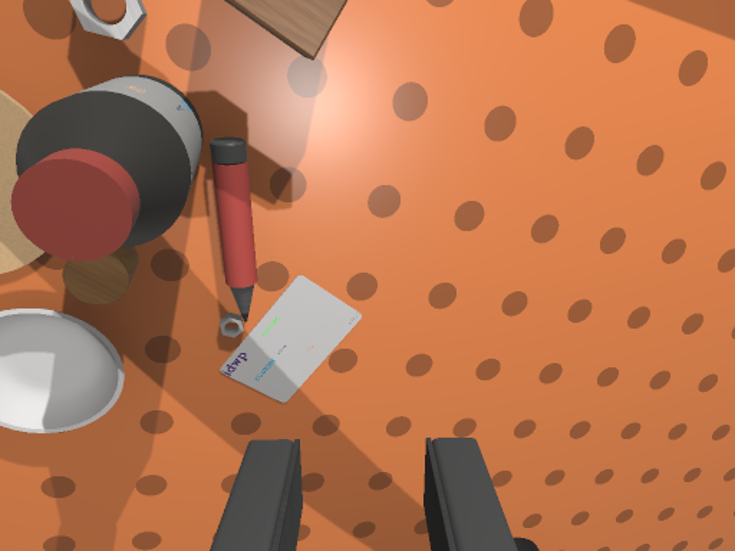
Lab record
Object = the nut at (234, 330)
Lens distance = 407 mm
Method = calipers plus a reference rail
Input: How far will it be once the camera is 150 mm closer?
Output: 257 mm
